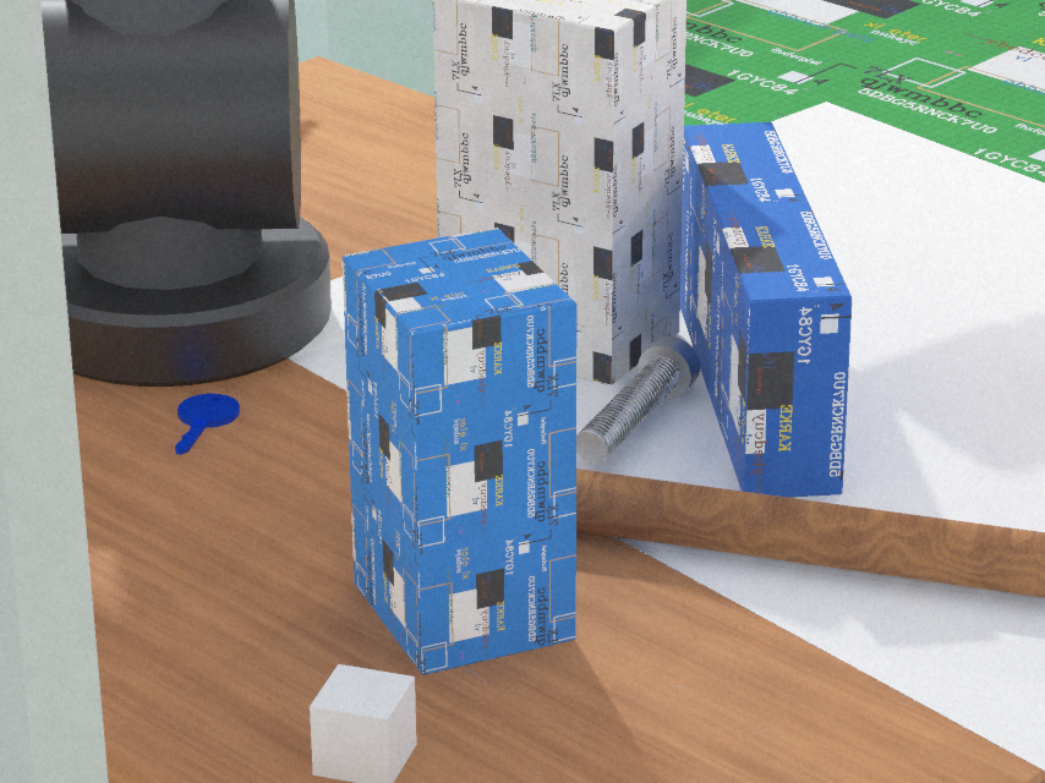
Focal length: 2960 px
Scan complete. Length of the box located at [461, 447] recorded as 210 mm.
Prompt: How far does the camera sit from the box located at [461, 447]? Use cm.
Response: 140.2

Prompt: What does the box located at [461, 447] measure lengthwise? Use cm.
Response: 21

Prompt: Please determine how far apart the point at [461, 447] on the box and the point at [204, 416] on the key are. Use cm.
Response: 32.5

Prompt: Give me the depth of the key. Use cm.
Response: 169.2

